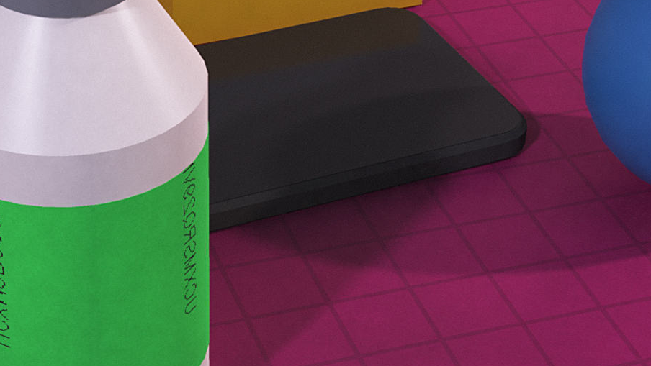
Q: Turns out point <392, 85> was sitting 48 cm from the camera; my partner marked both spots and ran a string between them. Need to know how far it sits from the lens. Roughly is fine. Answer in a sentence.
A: I'll go with the given 48 cm.
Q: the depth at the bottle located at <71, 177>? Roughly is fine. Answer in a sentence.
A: The depth is 32 cm.
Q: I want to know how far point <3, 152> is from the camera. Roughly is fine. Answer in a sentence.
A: The depth is 32 cm.
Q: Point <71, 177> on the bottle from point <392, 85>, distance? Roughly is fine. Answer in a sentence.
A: It comes to 17 cm.
